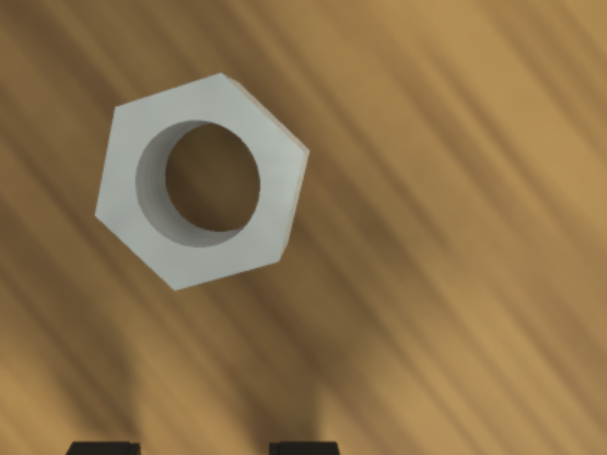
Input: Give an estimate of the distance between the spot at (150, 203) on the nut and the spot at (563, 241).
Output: Approximately 6.1 cm.
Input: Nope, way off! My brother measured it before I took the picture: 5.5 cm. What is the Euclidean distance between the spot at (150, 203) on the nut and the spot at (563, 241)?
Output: 5.5 cm.
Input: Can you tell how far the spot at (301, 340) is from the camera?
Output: Approximately 8.5 cm.
